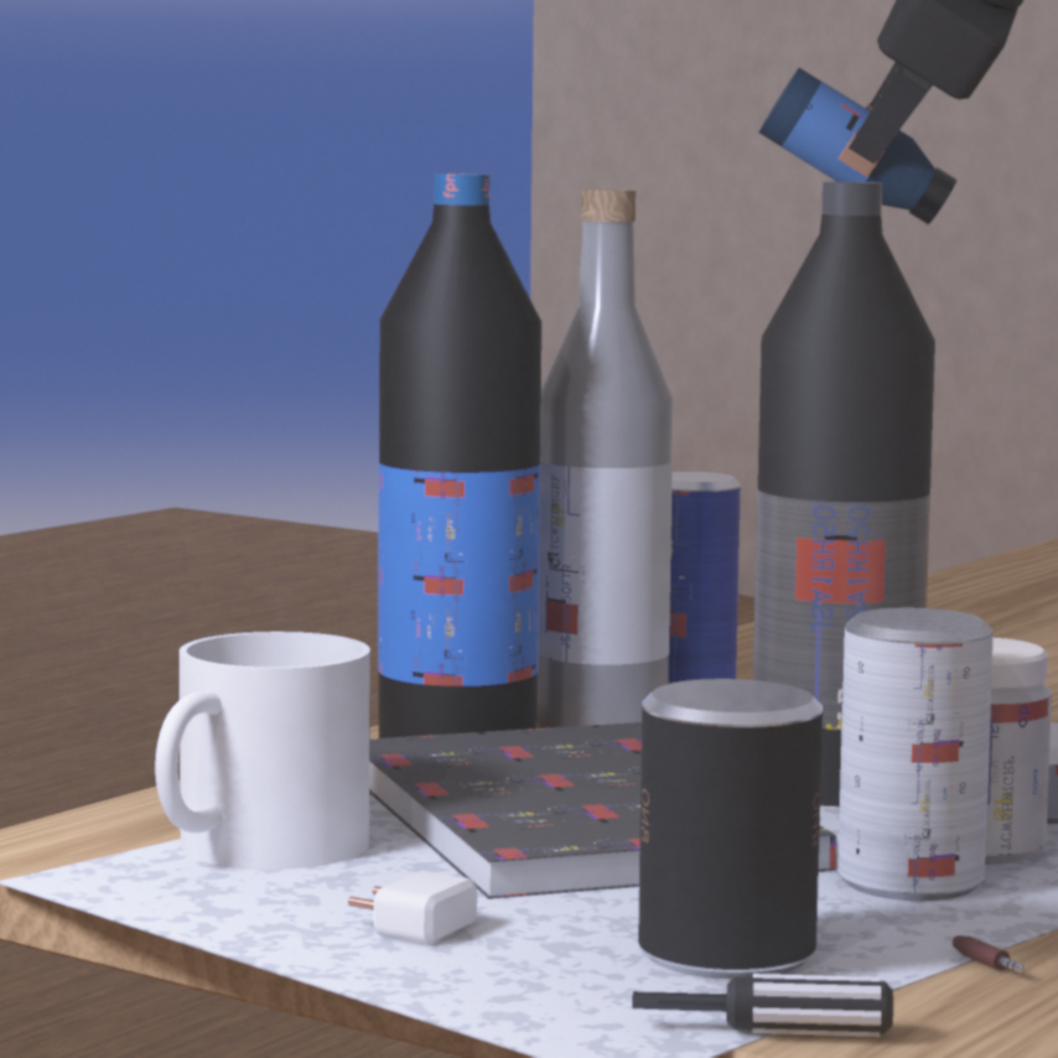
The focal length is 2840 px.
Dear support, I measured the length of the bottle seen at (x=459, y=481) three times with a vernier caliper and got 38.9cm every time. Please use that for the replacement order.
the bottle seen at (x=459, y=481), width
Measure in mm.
112 millimeters wide.
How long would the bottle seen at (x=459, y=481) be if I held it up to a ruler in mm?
It's 389 millimeters long.
